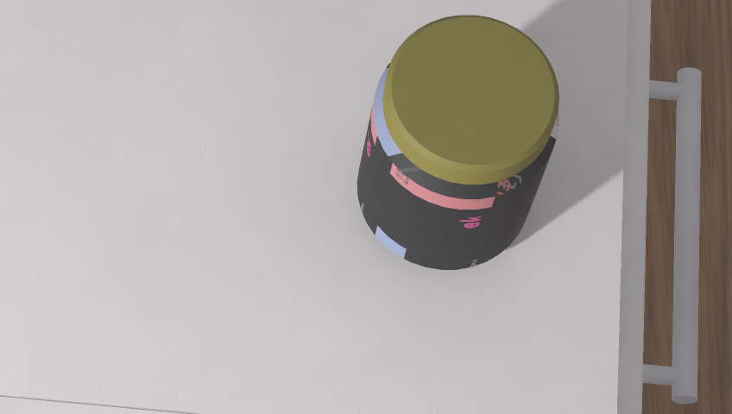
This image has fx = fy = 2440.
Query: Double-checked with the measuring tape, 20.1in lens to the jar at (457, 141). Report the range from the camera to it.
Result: The camera is separated from the jar at (457, 141) by 20.1in.
